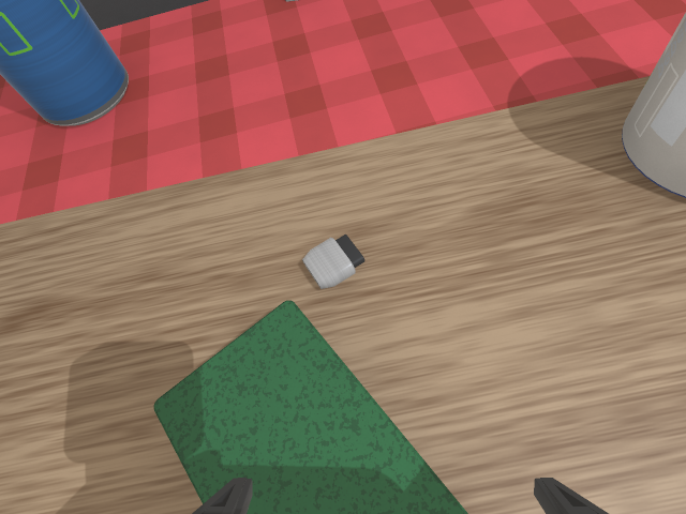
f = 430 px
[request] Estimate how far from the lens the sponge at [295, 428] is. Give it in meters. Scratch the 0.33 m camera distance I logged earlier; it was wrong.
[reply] Close to 0.15 m.
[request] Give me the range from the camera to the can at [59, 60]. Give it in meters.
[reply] Roughly 0.26 m.
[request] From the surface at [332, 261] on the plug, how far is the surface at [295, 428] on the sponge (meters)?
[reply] 0.08 m
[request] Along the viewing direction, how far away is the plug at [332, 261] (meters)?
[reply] It's roughly 0.2 m from the lens.
